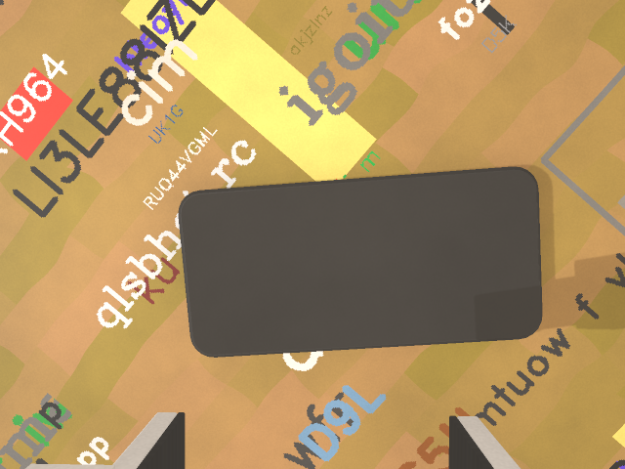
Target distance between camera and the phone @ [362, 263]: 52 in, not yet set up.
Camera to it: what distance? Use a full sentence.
The camera is separated from the phone @ [362, 263] by 8 in.
